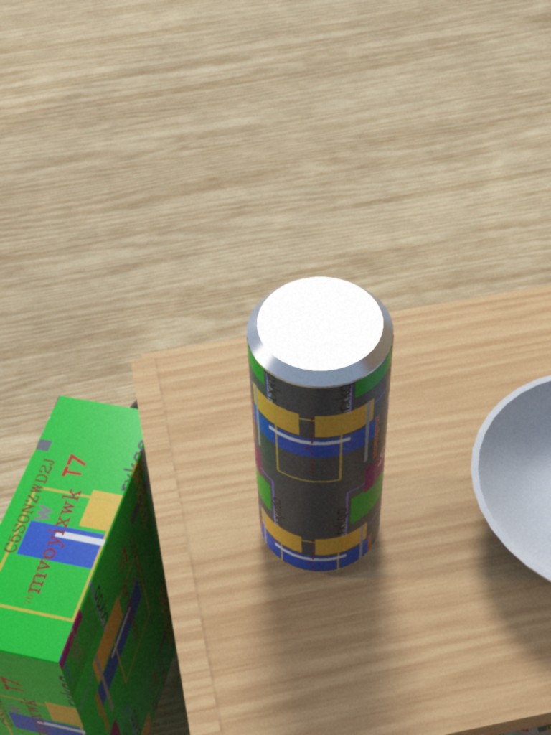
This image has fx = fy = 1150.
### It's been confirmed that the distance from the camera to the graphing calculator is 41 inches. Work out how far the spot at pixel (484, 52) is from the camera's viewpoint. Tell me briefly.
It's about 90 inches away.

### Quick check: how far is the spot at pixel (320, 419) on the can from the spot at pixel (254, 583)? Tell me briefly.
I'd say 5 inches.

